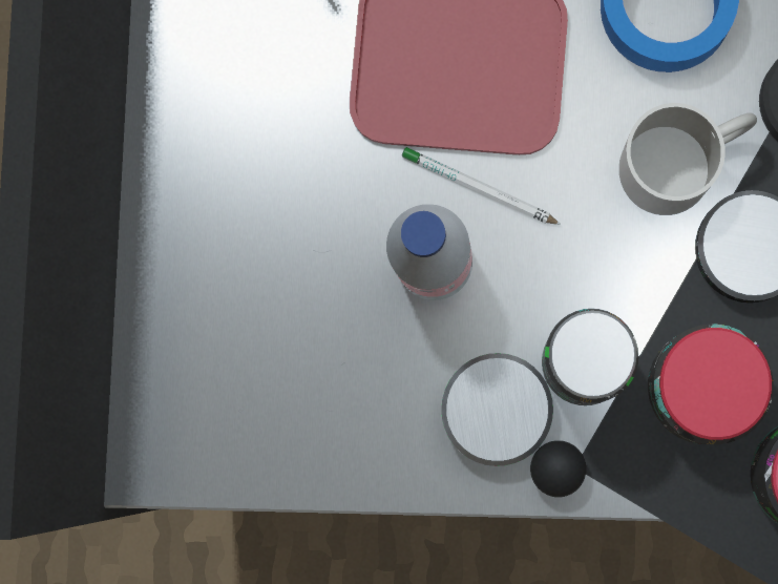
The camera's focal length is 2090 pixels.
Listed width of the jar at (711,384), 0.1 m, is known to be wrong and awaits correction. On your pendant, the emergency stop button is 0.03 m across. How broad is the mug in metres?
0.08 m.
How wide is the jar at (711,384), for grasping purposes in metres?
0.09 m.
